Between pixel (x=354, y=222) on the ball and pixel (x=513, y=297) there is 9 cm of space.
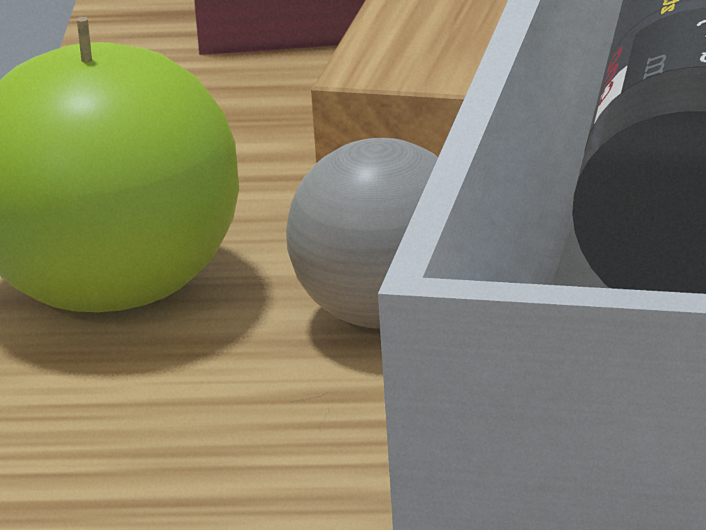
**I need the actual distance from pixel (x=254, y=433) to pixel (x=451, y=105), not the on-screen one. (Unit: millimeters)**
86mm

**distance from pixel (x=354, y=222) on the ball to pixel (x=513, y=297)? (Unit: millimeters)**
90mm

